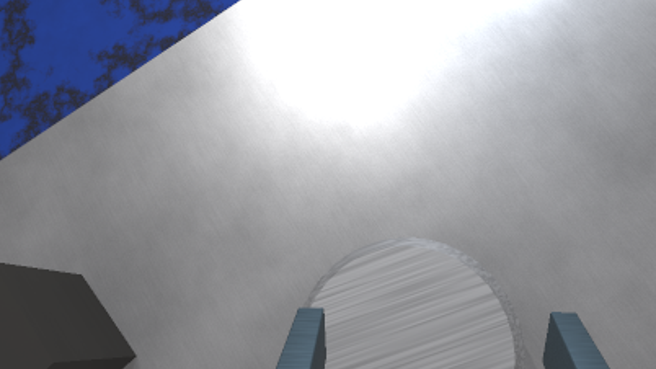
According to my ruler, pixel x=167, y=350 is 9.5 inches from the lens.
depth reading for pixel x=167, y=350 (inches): 9.5
